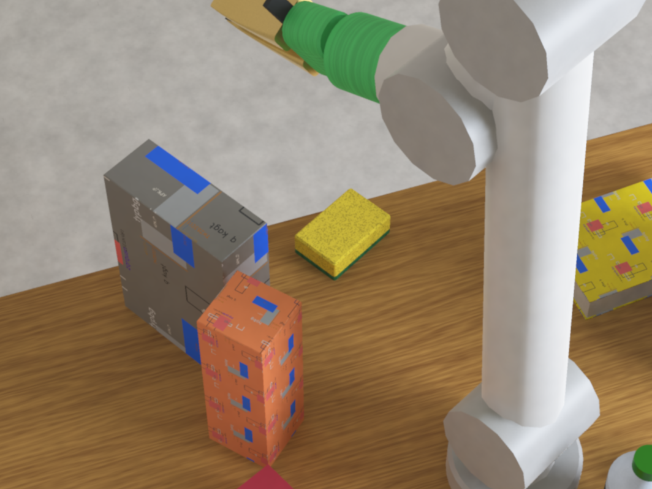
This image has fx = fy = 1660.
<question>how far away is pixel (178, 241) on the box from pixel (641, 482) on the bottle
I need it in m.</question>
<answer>0.467</answer>
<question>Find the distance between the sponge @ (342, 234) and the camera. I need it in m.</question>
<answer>1.732</answer>
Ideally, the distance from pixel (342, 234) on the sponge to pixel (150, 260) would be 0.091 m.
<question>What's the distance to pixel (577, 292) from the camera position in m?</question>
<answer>1.704</answer>
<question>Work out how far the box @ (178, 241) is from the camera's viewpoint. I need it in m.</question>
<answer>1.519</answer>
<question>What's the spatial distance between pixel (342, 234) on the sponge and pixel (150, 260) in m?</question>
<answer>0.234</answer>
